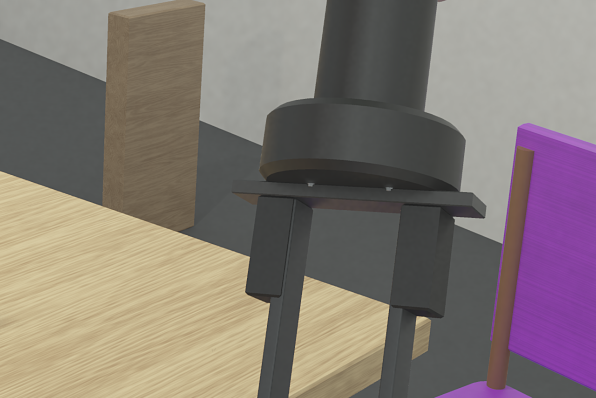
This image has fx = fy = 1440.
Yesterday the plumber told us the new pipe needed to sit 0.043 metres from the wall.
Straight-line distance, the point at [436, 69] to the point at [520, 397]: 2.09 metres.
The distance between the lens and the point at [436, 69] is 4.04 metres.
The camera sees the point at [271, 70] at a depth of 4.57 metres.
